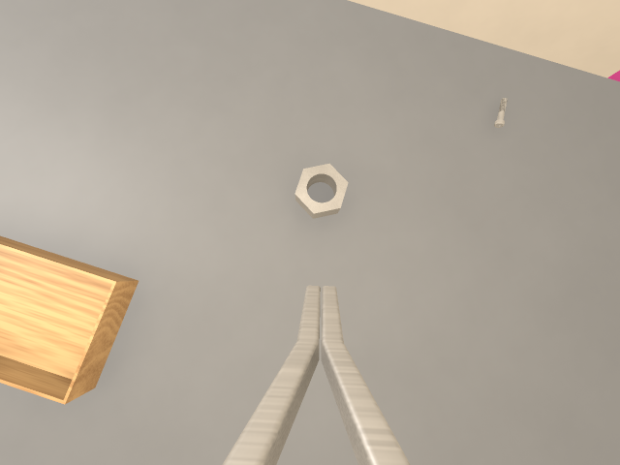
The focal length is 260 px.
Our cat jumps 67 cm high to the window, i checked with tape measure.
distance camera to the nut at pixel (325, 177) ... 22 cm
